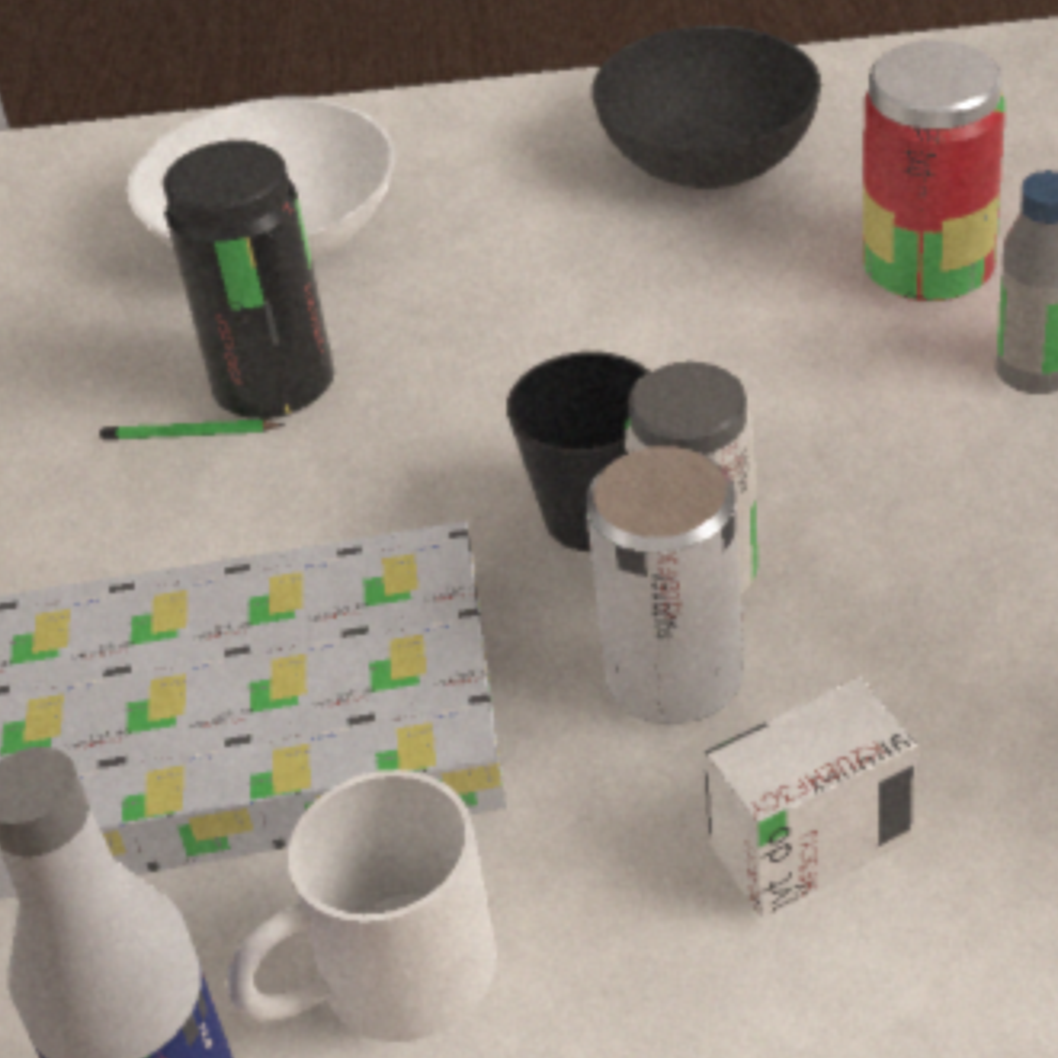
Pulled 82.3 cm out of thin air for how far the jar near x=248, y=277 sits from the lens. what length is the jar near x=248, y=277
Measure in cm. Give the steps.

Distance from the camera ≈ 107.9 cm
Edge pixels: (215, 142), (283, 415)
Span in the image = √((283 − 215)² + (415 − 142)²) = 281 px
Focal length ≈ 2020 px
True span = distance from the camera × span in the image / focal length = 107.9 × 281 / 2020 = 15.0 cm
